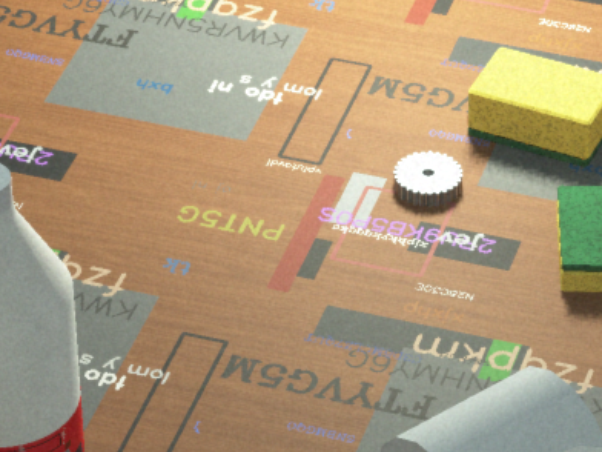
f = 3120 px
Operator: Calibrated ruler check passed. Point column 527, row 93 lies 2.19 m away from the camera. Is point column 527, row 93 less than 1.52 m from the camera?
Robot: nope
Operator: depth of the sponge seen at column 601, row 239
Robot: 2.09 m
